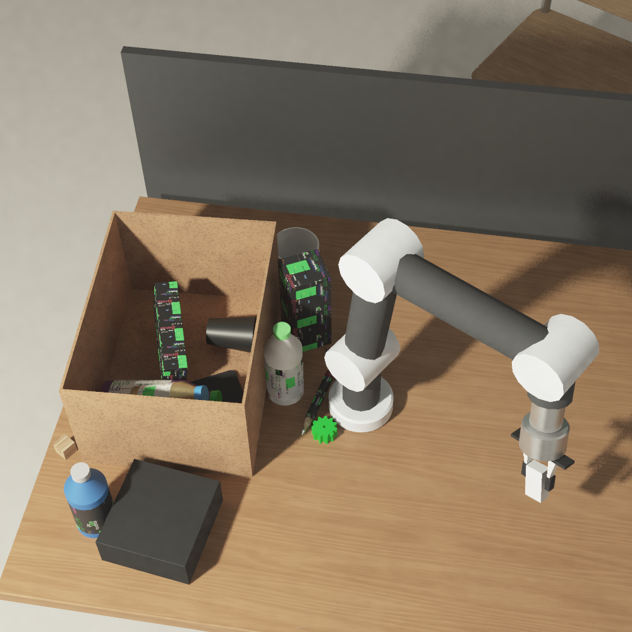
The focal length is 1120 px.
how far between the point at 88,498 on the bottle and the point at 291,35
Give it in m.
Looks like 2.62 m.
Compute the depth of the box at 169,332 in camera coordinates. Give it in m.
I'd estimate 2 m.
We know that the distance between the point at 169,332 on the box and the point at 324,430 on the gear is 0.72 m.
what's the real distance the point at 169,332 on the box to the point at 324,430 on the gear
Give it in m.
The stated value is 0.72 m.
